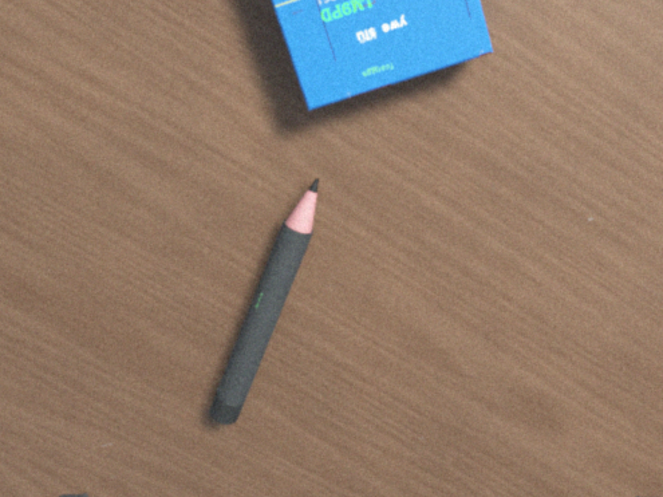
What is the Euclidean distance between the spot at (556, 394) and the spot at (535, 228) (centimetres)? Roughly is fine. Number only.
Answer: 8
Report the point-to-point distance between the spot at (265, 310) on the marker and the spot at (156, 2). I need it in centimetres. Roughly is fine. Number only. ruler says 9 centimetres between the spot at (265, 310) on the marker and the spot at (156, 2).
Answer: 9
